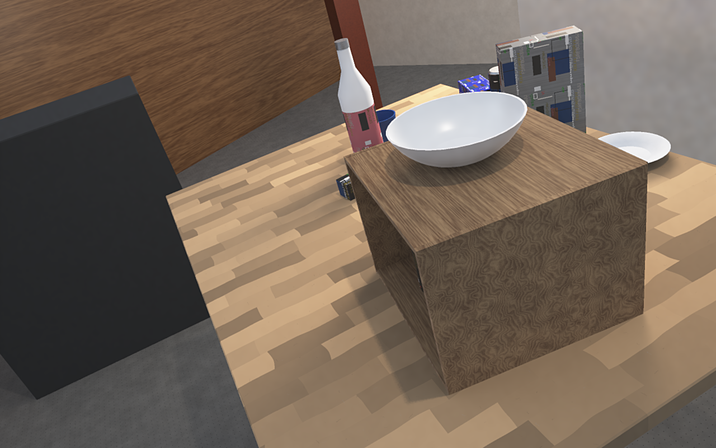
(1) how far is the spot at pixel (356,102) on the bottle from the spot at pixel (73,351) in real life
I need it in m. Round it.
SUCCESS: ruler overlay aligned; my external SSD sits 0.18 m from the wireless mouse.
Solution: 1.65 m
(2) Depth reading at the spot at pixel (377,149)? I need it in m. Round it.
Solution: 0.82 m
